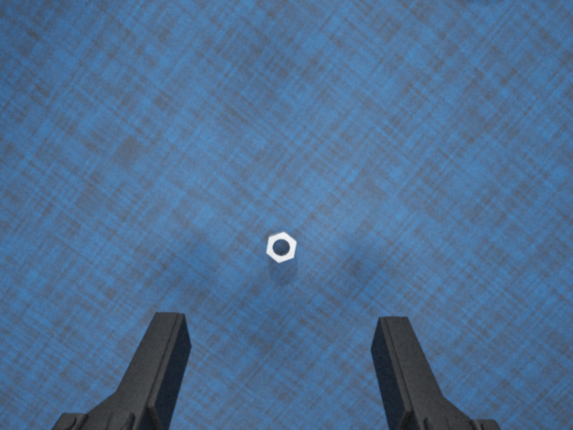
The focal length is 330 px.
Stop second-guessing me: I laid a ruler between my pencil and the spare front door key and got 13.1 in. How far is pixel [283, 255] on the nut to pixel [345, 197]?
Looks like 2 in.

